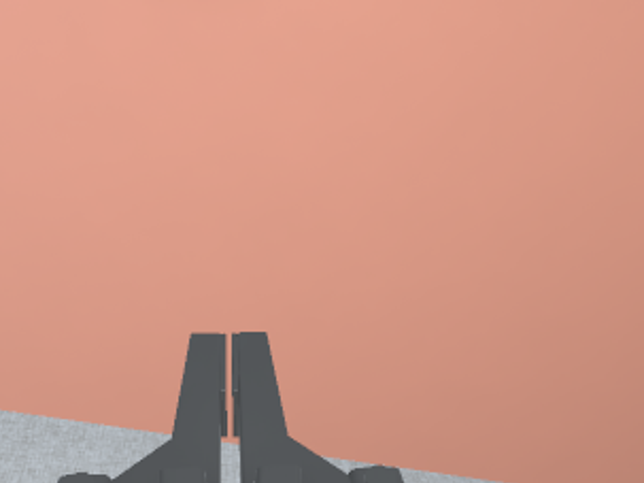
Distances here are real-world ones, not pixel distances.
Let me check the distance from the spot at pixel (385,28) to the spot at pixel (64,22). 18.5 centimeters or so.
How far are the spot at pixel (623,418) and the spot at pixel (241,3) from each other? roughly 48 centimeters
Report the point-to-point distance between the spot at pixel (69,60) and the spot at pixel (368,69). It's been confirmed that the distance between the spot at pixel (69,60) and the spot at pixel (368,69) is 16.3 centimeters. 16.3 centimeters, as you mentioned.
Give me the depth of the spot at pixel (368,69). 35 centimeters.
